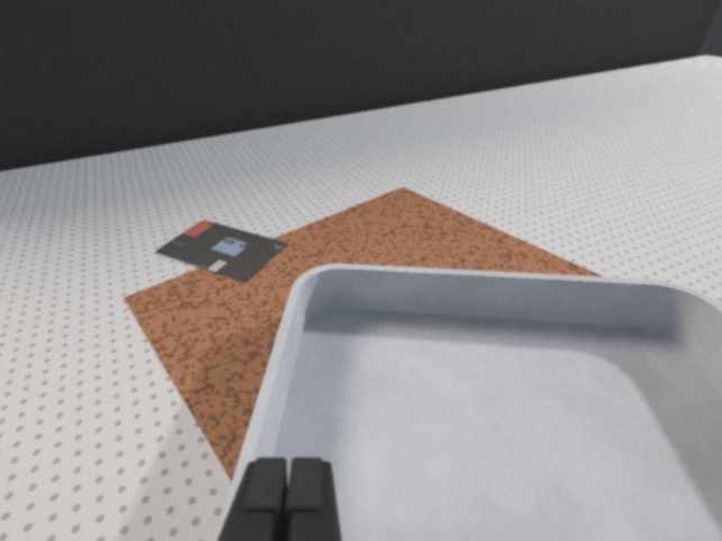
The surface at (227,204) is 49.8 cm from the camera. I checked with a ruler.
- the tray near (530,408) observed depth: 27.3 cm.
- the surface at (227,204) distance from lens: 49.8 cm.
